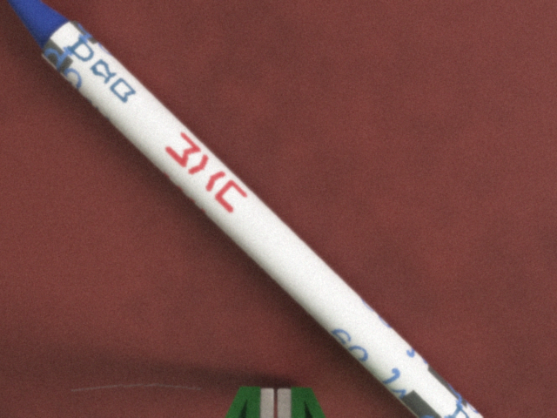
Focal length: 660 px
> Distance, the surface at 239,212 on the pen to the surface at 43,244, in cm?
4.2
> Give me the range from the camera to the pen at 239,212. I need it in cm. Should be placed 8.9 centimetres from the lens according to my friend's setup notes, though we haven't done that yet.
9.7
